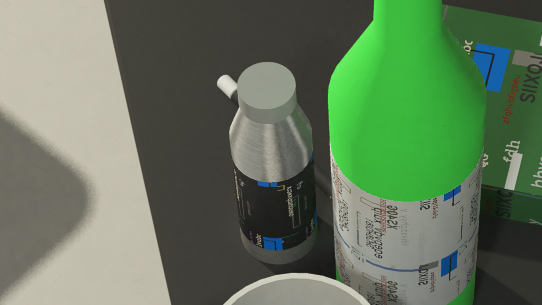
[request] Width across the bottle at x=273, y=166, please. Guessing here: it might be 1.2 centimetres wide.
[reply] 4.3 centimetres
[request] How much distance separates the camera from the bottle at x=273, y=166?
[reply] 103.5 centimetres
